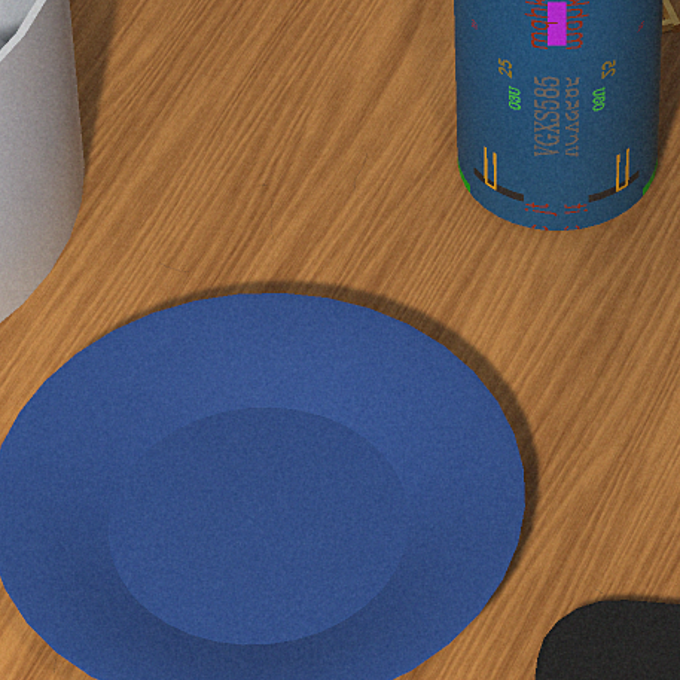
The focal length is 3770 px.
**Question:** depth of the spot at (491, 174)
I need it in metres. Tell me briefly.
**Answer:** About 1.29 meters from the camera.

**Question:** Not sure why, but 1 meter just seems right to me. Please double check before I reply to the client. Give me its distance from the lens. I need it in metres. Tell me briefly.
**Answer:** Roughly 1.29 meters.

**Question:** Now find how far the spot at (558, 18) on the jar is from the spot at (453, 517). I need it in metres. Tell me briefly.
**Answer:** The distance is about 0.16 meters.

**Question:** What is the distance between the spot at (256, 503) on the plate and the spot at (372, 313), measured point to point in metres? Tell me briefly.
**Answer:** Straight line: 0.08 meters.

